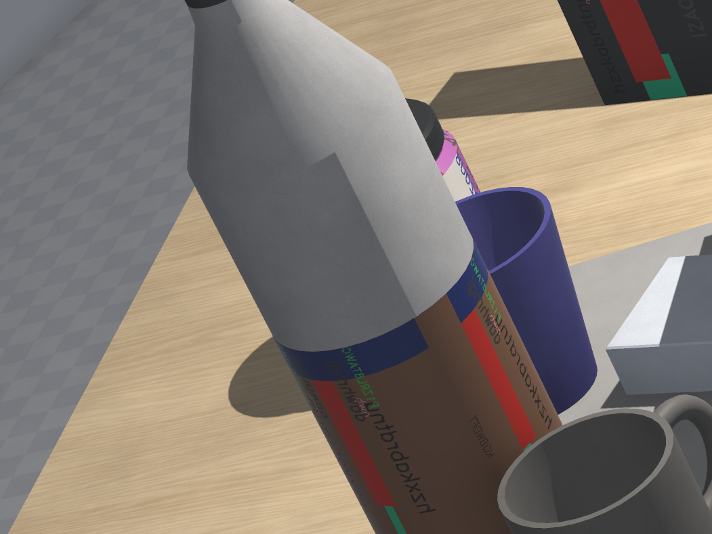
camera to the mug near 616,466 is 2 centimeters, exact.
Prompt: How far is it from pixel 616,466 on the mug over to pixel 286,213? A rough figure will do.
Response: Around 18 centimeters.

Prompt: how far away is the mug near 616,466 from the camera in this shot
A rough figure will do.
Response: 2 centimeters can't be right. It looks like about 140 centimeters.

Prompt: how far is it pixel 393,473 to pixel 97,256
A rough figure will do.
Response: About 246 centimeters, straight-line.

